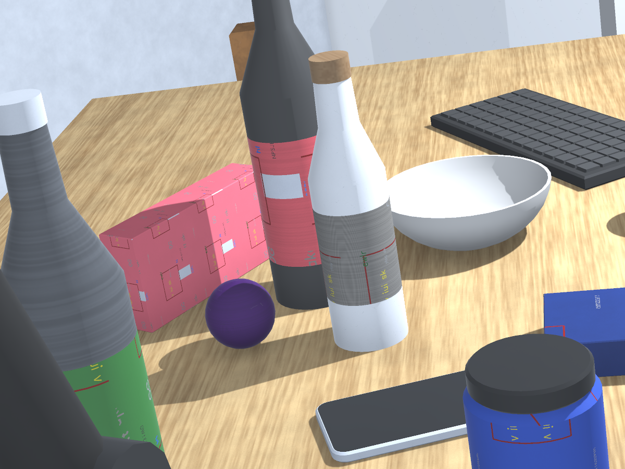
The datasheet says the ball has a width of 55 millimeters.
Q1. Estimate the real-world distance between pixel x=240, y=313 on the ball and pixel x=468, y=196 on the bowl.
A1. 320 millimeters

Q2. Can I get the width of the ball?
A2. 55 millimeters

